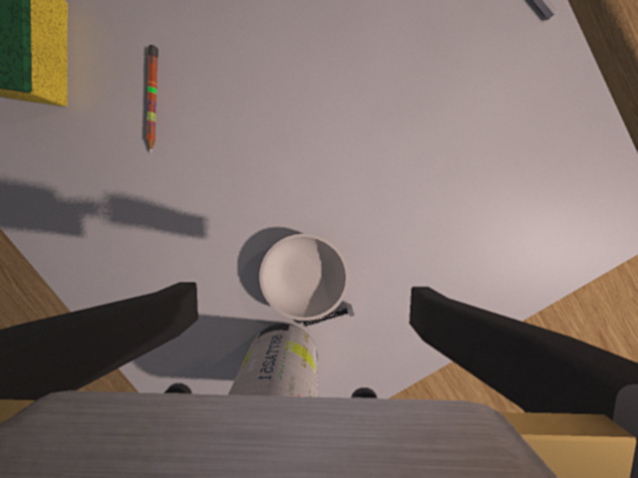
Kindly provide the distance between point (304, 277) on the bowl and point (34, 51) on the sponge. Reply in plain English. 30.2 centimeters or so.
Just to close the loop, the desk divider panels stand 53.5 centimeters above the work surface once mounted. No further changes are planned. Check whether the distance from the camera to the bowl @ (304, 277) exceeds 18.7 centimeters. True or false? True
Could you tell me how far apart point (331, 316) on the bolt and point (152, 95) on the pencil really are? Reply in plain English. About 27.6 centimeters apart.
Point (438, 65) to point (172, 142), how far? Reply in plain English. I'd say 26.7 centimeters.
